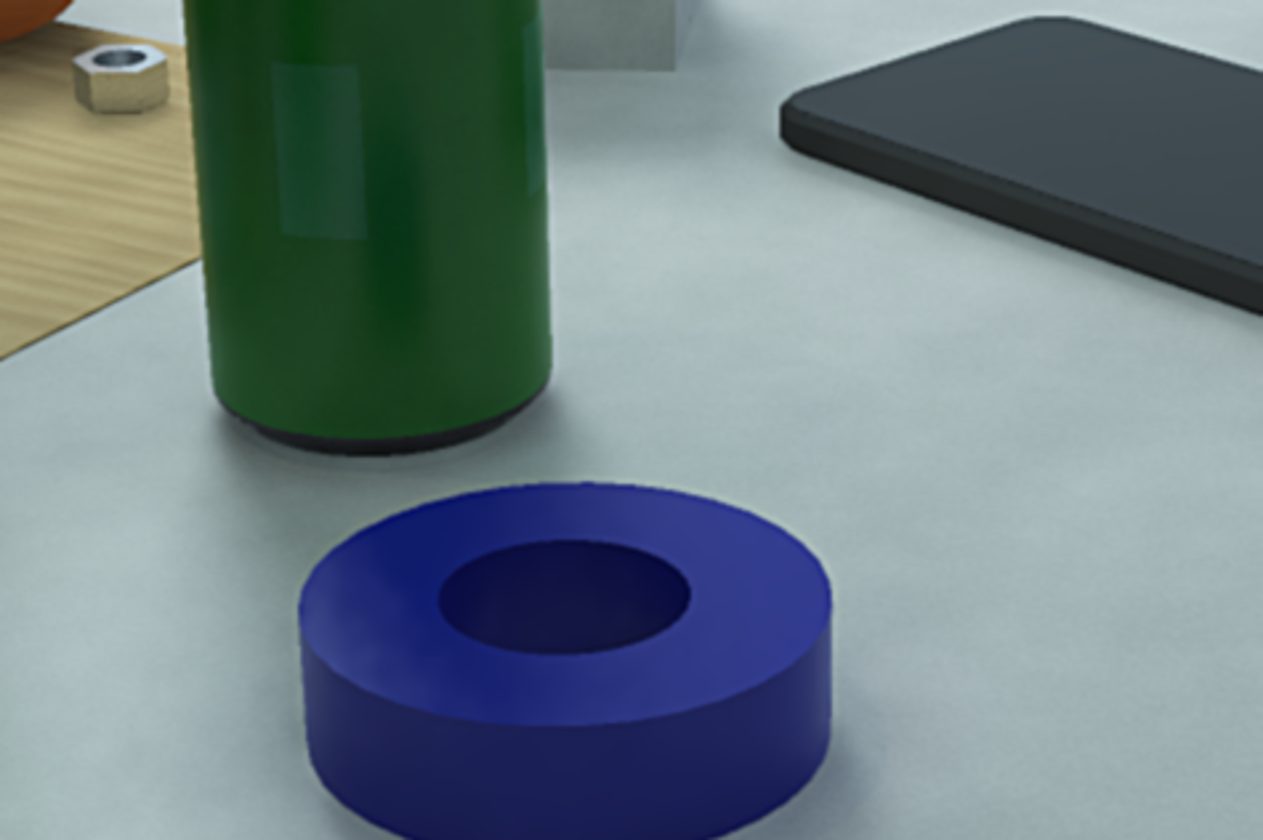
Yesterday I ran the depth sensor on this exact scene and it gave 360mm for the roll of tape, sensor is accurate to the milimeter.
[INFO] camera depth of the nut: 582mm
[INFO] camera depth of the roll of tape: 360mm
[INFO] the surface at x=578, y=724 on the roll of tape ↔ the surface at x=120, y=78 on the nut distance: 253mm
